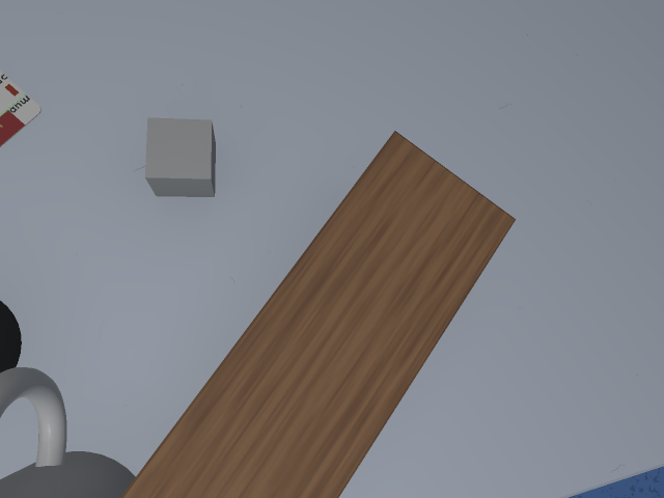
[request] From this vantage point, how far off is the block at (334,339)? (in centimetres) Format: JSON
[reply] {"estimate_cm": 18.3}
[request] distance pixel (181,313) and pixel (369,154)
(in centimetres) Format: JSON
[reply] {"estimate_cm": 12.4}
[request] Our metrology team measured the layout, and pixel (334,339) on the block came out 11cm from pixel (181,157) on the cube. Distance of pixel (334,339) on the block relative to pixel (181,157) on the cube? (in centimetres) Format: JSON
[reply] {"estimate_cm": 11}
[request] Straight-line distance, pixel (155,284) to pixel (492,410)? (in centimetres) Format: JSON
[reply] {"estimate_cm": 17.1}
